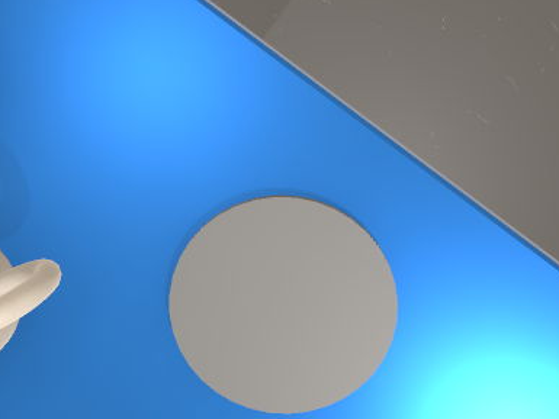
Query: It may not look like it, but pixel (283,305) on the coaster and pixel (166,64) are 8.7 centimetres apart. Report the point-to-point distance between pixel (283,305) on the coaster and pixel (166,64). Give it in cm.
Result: 8.7 centimetres.
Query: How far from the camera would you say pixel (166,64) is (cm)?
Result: 27.2 centimetres.
